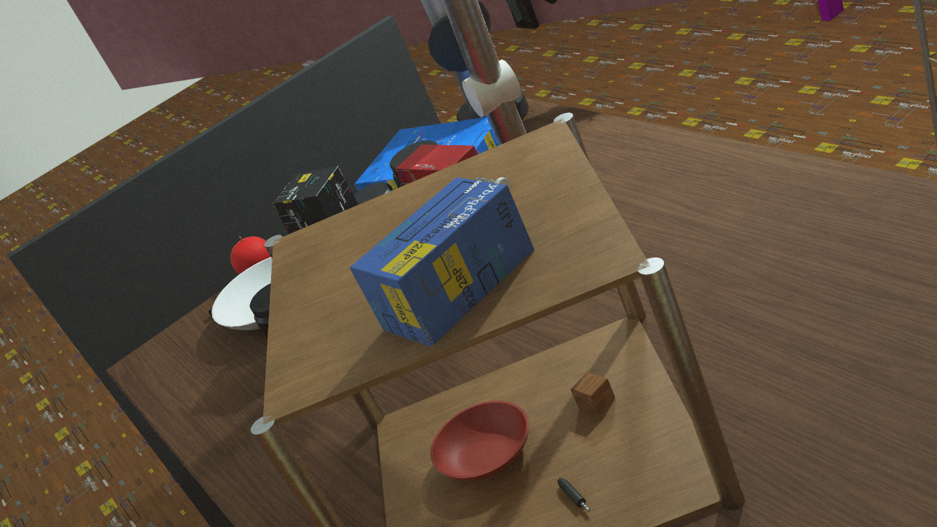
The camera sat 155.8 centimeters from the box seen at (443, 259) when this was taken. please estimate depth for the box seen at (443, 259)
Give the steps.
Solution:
Depth ≈ 155.8 cm, as given
No estimate is needed, so the answer is 155.8 cm.
